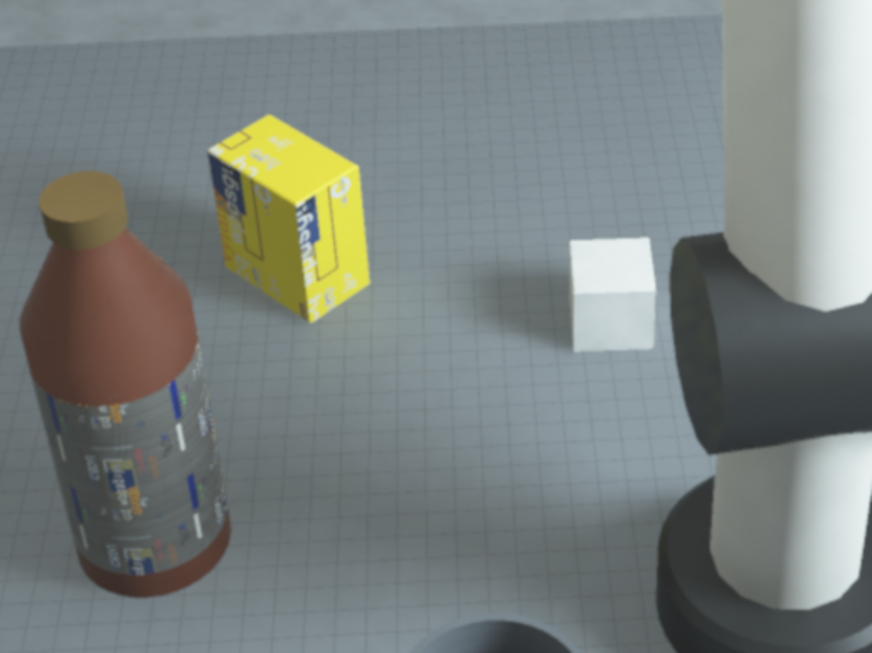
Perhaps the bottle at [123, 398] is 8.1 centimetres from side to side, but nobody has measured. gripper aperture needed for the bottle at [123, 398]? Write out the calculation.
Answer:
Distance from the camera ≈ 70.2 cm
Opposite edges: (39, 403), (203, 362)
Size in the image = √((203 − 39)² + (403 − 362)²) = 169 px
Focal length ≈ 1830 px
Real size = distance from the camera × size in the image / focal length = 70.2 × 169 / 1830 = 6.5 cm
